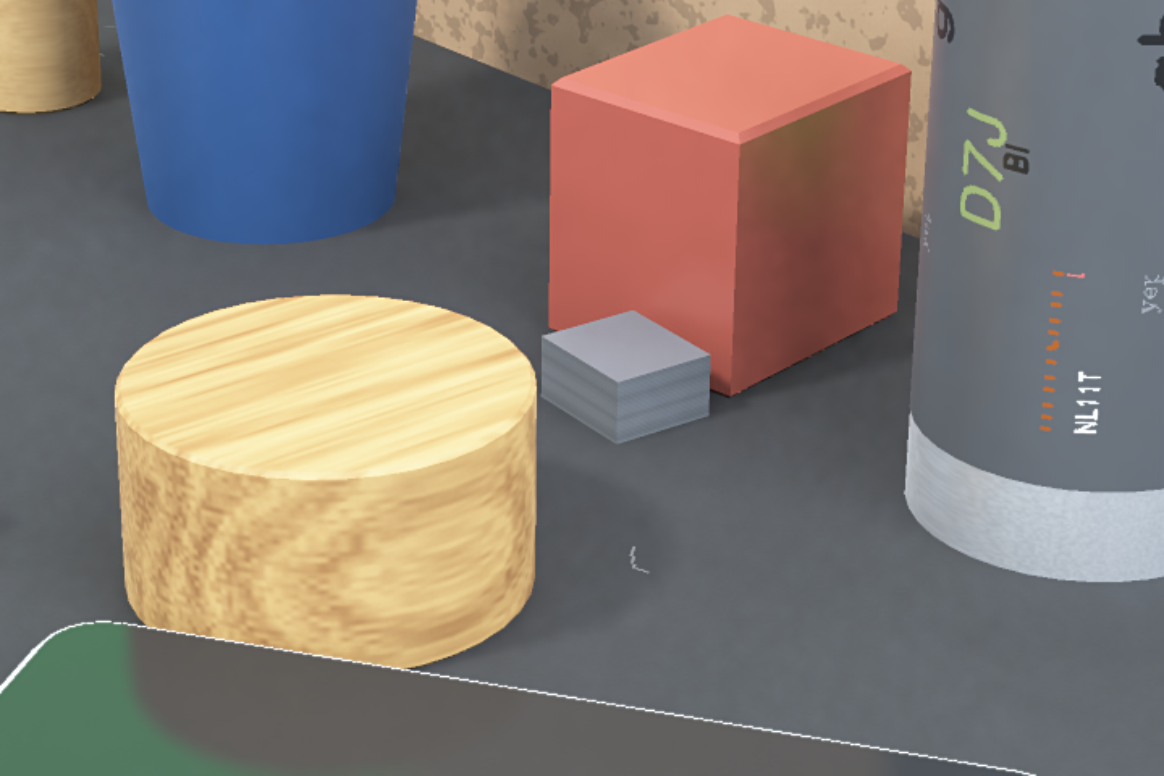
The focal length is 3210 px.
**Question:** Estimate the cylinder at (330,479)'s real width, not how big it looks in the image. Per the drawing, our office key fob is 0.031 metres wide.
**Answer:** Edge to edge, the cylinder at (330,479) spans 0.059 metres.

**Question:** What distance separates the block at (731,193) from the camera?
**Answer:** The block at (731,193) has a depth from the camera of 0.516 metres.

